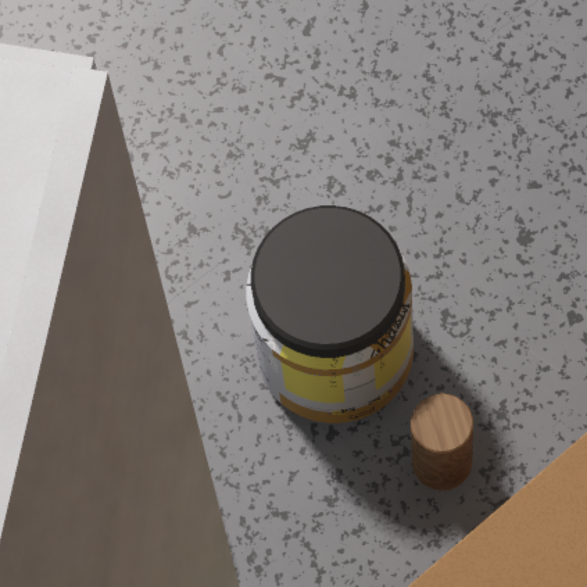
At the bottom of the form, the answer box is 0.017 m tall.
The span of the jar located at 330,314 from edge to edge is 0.07 m.
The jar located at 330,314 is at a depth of 1.27 m.
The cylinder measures 0.03 m across.
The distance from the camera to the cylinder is 1.29 m.
